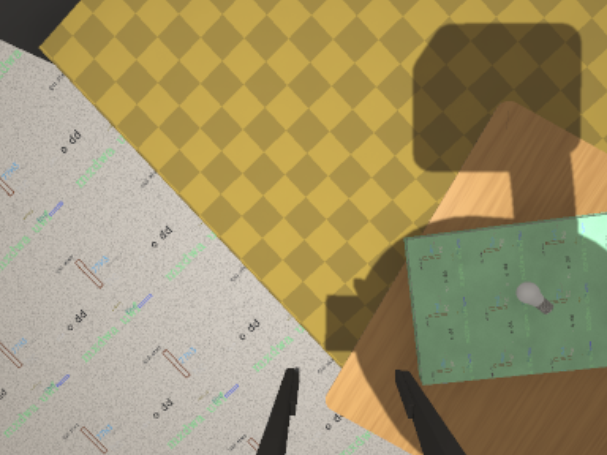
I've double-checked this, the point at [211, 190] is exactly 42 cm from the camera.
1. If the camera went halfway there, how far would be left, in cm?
21 cm.
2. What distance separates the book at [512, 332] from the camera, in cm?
38.4 cm.
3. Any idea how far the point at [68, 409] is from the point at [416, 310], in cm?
99.5 cm.
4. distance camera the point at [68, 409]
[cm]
105.5 cm.
